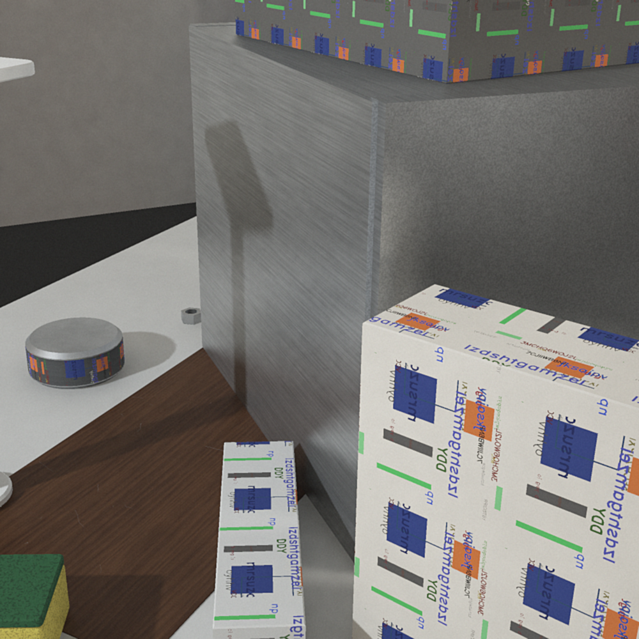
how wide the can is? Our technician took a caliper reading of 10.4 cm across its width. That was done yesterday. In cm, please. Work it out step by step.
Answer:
True size ≈ 10.4 cm (your figure)
Answer: 10.4 cm
